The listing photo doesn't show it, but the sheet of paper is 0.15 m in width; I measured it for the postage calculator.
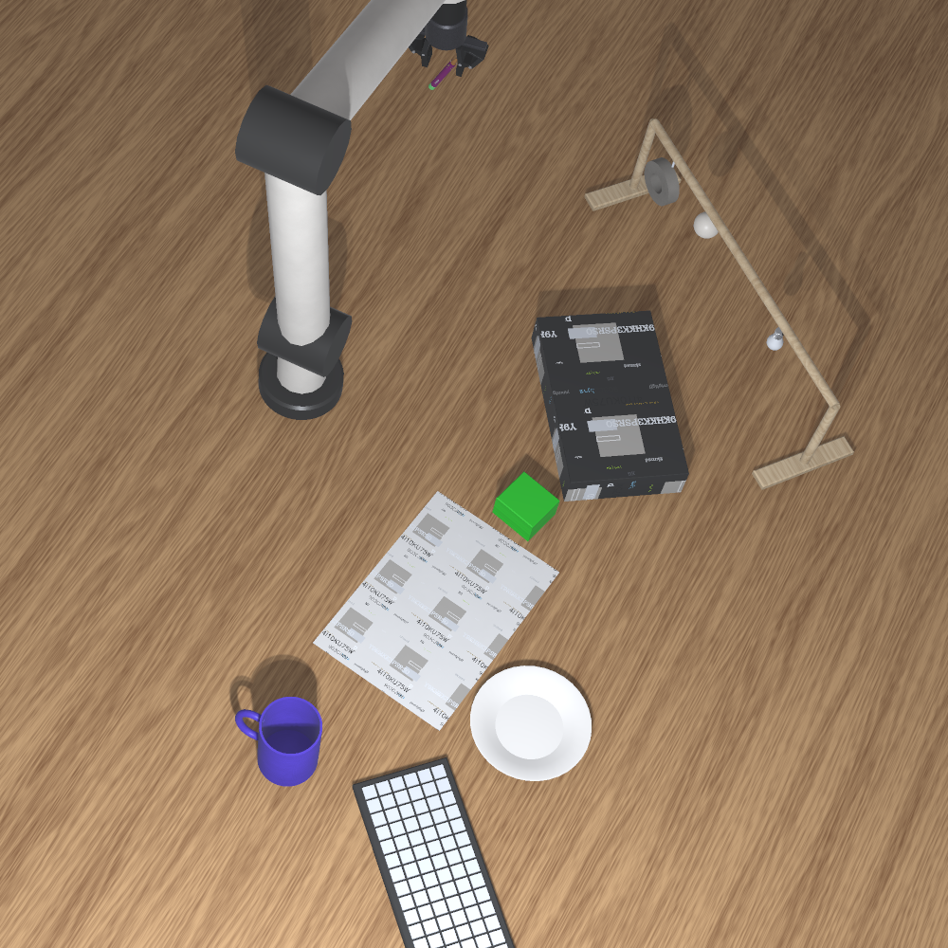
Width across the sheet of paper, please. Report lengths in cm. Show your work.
Physical size = 15.0 cm (your figure)
There's nothing to calculate: the width is 15.0 cm.
